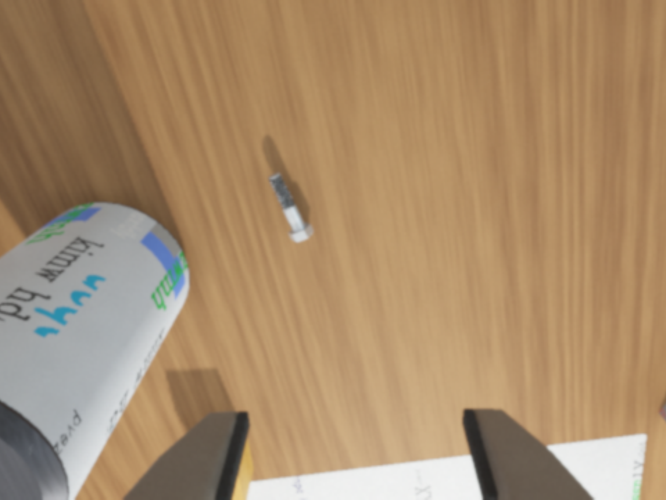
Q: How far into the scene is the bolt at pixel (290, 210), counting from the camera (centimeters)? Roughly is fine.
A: 22 centimetres
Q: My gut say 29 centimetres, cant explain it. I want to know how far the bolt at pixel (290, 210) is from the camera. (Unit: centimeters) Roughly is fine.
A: 22 centimetres
